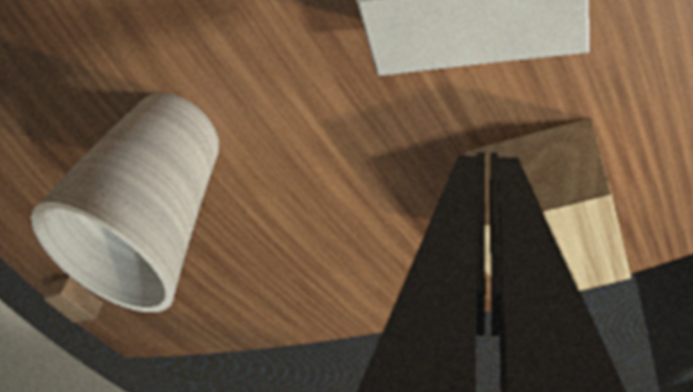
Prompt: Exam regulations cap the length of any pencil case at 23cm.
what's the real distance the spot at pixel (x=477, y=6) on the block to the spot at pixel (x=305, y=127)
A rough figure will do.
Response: 11cm

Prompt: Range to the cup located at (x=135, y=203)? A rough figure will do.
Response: 18cm

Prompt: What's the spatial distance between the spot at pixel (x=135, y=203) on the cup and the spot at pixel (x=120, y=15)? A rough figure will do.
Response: 8cm

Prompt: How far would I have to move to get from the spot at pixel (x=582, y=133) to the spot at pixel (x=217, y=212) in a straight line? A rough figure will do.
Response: 20cm

